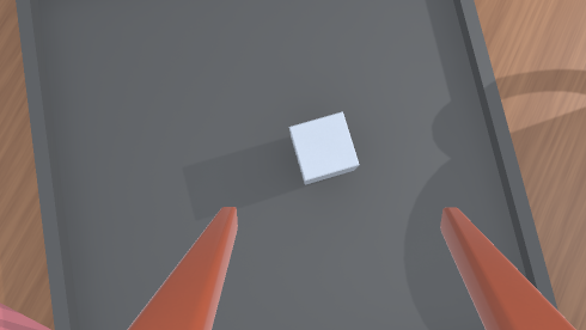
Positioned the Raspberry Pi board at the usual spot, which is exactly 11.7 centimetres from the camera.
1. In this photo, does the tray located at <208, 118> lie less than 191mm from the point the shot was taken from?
no
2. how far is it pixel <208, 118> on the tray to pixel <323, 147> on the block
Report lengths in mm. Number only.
65
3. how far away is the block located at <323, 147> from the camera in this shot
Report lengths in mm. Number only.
204
